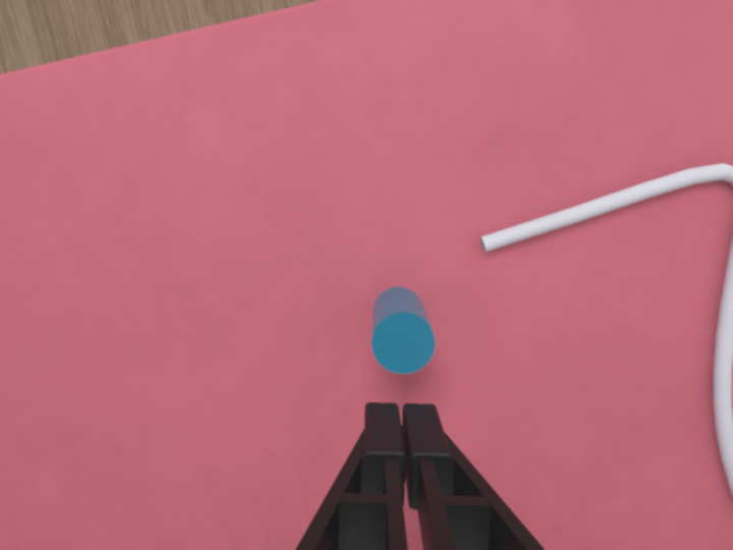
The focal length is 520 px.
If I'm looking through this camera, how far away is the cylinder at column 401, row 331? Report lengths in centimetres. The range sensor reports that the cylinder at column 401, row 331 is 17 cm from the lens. 17 cm
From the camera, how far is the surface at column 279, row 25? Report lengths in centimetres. 20.1 cm
